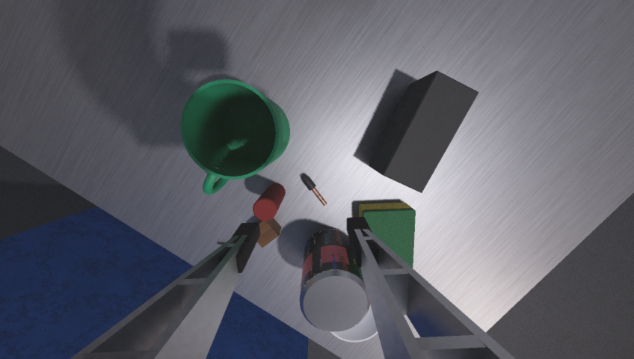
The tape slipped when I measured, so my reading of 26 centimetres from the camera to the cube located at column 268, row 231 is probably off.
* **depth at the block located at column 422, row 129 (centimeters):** 24
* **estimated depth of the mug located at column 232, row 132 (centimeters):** 31
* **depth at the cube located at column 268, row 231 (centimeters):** 31
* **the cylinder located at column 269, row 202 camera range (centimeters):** 25
